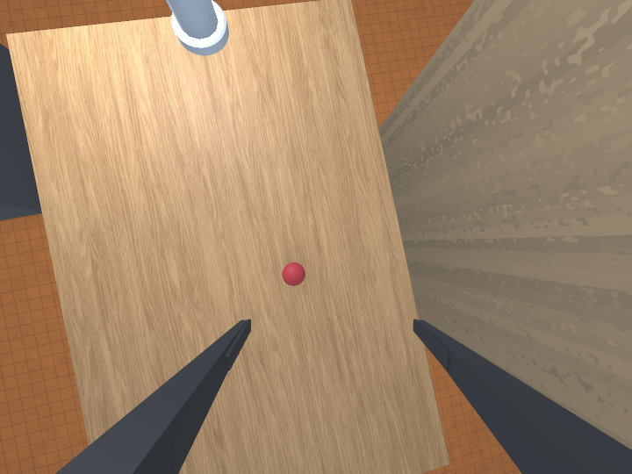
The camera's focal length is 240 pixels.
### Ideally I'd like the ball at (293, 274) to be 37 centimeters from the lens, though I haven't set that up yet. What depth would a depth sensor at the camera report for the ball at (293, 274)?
38.5 centimeters

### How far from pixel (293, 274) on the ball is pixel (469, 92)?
62.3 centimeters

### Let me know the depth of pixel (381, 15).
123.8 centimeters

